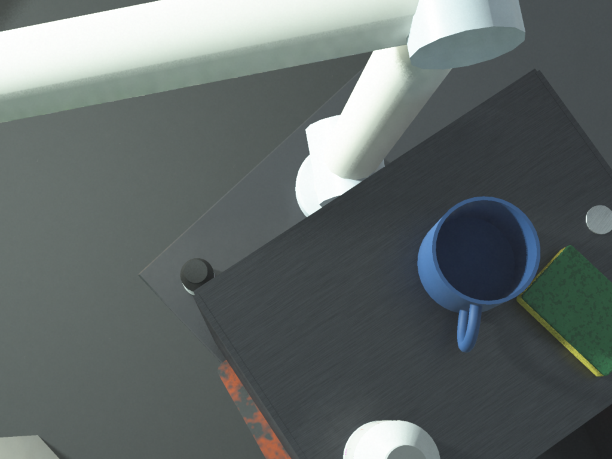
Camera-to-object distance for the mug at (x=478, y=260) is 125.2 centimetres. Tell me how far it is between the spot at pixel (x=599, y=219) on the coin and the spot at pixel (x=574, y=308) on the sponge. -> 12 centimetres
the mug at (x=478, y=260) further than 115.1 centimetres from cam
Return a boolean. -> true
